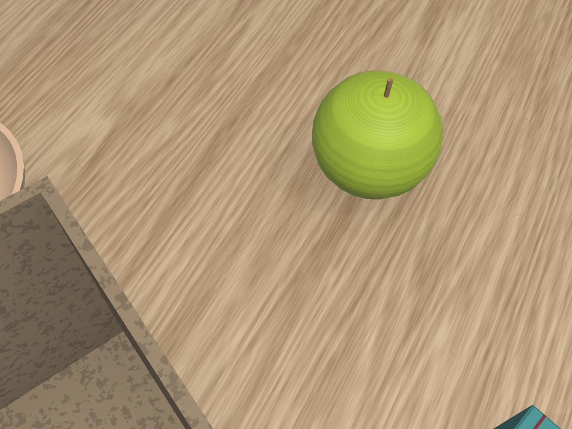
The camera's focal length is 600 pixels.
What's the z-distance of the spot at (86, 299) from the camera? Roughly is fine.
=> 9 inches.
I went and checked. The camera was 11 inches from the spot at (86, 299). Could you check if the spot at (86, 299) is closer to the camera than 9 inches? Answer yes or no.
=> No.
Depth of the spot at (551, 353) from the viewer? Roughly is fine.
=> 13 inches.
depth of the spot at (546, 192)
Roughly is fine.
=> 15 inches.
